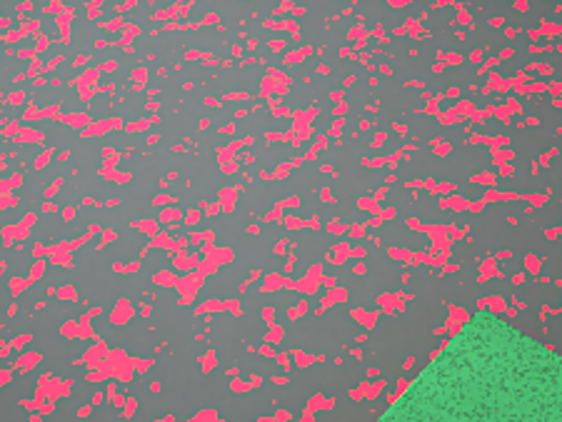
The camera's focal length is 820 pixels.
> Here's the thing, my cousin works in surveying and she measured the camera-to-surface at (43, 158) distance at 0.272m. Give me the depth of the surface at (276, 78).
0.278m
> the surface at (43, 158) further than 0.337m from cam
no
